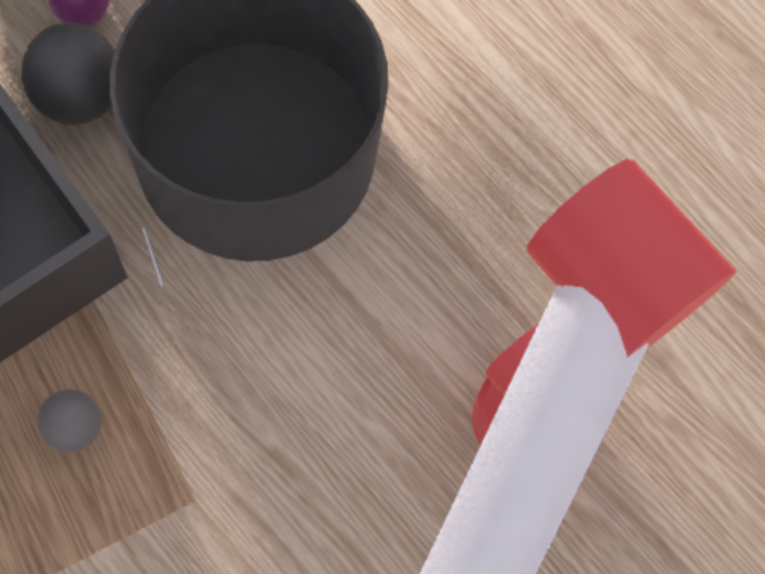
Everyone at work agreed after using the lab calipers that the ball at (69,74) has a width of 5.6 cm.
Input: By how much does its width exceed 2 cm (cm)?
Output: 3.6
